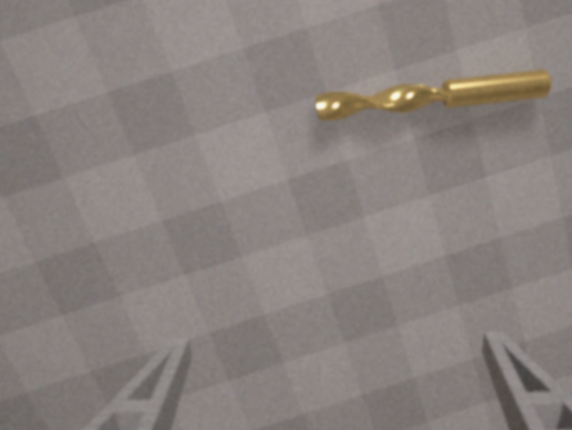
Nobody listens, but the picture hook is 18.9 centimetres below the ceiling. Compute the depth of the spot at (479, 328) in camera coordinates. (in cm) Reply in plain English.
Around 20.9 centimetres.
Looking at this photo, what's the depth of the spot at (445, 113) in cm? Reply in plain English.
It's about 18.1 centimetres away.
